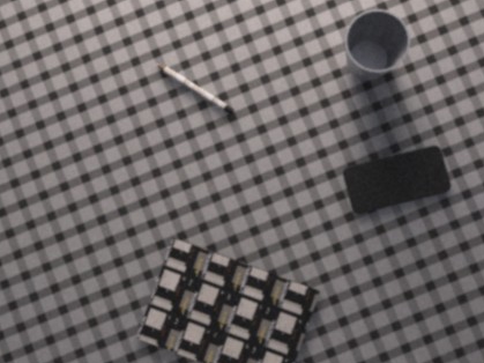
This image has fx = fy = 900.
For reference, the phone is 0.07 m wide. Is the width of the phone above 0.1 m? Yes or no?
no
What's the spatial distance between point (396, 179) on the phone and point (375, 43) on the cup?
roughly 0.21 m
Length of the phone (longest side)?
roughly 0.15 m
